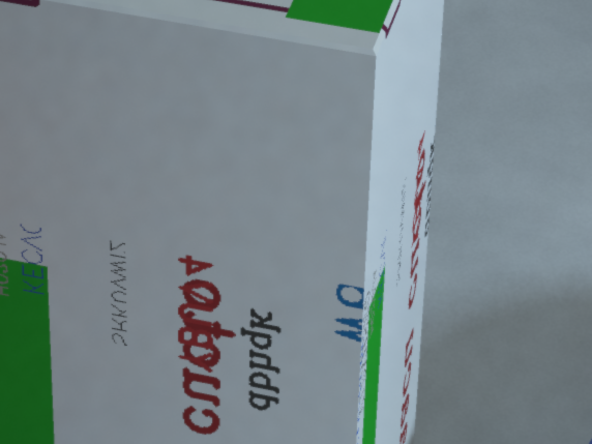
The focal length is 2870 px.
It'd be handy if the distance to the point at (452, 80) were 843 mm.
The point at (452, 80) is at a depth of 764 mm.
